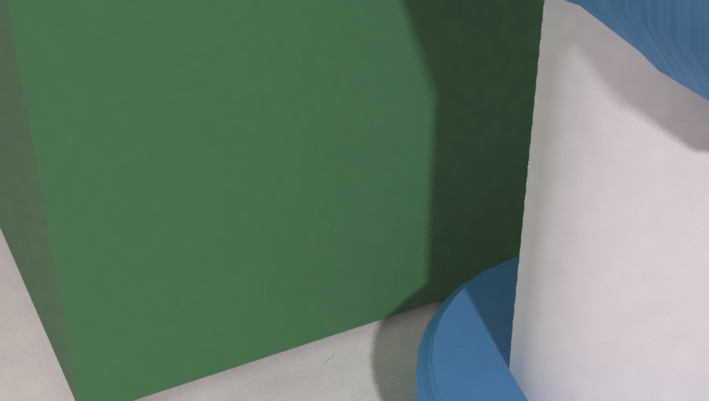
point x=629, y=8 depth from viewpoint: 8 inches
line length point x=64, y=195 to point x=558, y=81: 5 inches
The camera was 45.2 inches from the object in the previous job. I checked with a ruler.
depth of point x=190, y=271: 12.6 inches
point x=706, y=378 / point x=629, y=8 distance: 3.8 inches
